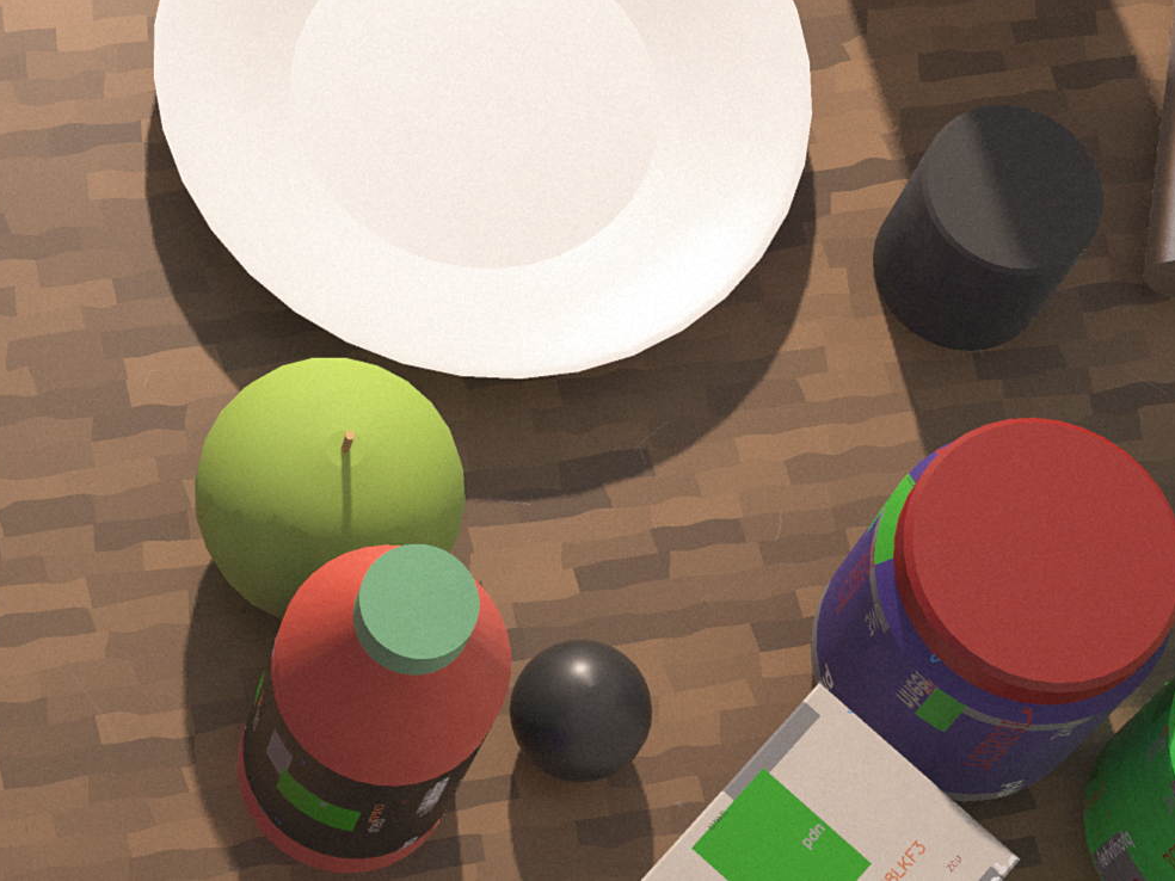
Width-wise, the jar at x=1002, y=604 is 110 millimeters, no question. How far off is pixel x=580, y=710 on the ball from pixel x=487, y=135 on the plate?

It comes to 201 millimeters.

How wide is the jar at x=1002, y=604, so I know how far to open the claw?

The stated value is 110 millimeters.

